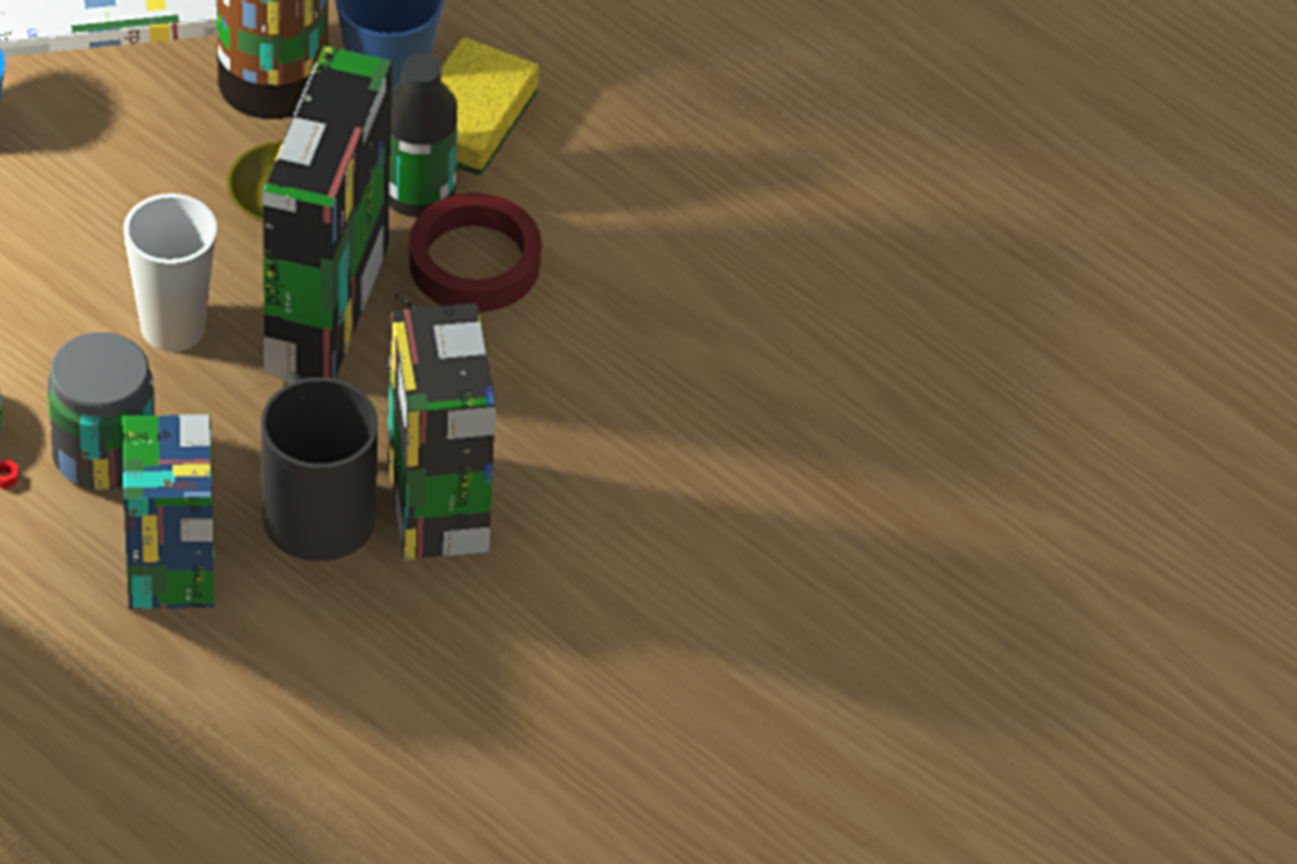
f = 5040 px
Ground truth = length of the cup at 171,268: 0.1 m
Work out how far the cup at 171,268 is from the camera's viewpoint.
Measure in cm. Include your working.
Real span = 10.0 cm (your figure)
Opposite edges: (169, 194), (169, 350)
Span in the image = 350 - 194 = 156 px
Distance = focal length * real span / span in the image = 5040 * 10.0 / 156 = 323.1 cm
